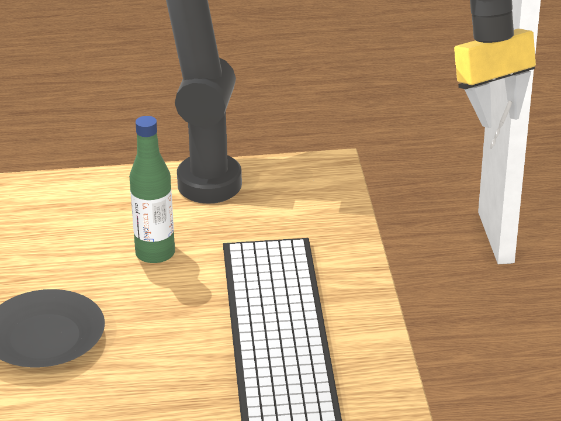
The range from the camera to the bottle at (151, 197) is 2.23 meters.
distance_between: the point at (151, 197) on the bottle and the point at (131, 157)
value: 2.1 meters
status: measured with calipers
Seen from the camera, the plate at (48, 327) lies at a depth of 2.3 meters.
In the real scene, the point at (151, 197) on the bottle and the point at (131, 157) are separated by 2.1 meters, point to point.
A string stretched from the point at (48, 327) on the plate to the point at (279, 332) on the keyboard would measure 0.35 meters.
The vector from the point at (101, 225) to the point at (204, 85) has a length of 0.29 meters.
